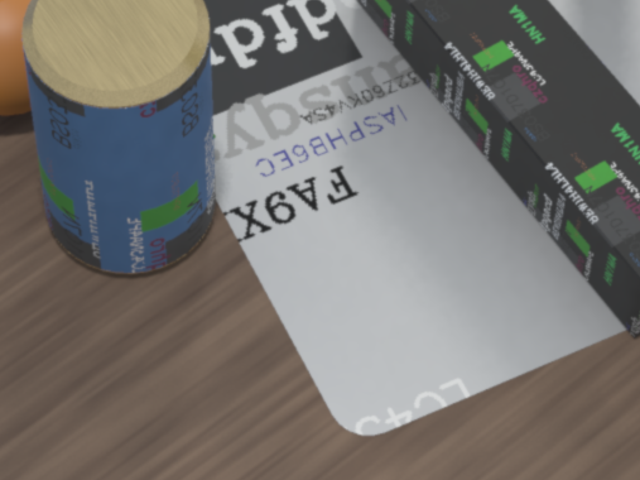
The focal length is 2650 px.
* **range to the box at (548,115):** 100.6 cm.
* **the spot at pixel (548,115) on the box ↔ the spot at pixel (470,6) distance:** 5.8 cm.
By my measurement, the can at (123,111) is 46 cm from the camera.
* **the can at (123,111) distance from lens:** 46 cm.
